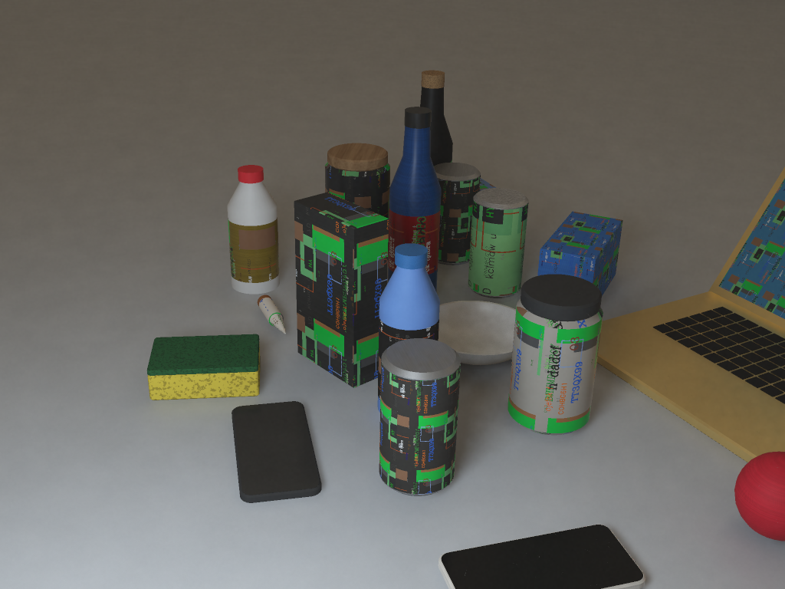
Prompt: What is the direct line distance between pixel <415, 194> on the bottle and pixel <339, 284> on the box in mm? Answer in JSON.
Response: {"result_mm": 194}

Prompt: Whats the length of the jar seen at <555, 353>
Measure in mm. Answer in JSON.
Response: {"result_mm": 150}

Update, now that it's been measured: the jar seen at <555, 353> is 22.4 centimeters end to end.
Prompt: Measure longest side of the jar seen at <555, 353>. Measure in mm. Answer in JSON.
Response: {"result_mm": 224}

